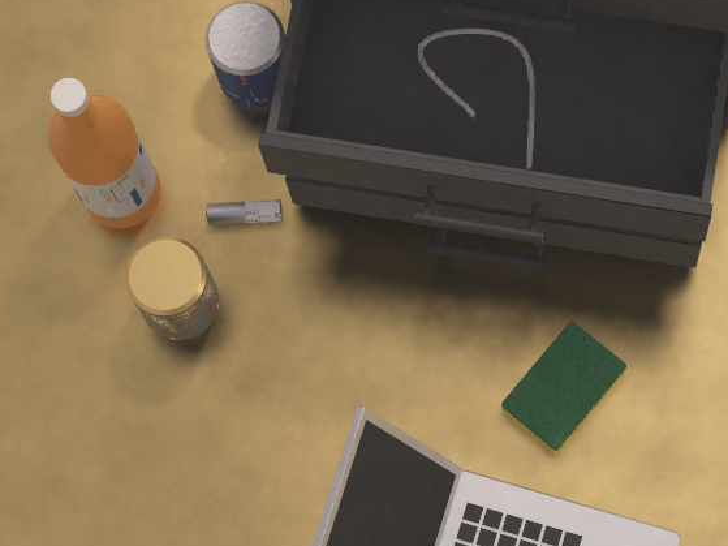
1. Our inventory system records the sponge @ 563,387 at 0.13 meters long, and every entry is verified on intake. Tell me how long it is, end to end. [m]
0.13 meters
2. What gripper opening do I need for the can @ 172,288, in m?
0.09 meters
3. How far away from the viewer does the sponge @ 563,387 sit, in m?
3.02 meters
